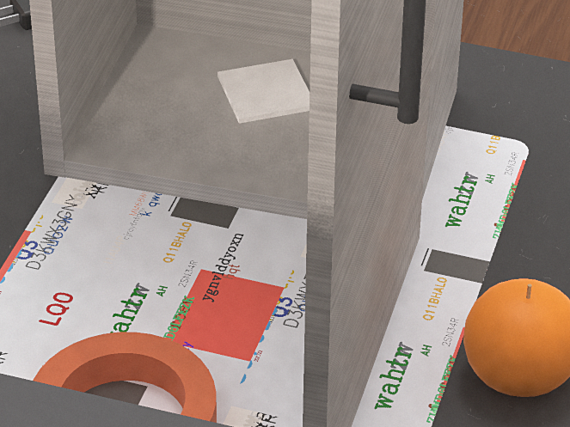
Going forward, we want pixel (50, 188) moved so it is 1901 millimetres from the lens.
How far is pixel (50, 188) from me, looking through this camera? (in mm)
1420 millimetres.
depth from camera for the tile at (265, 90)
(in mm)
1473 millimetres.
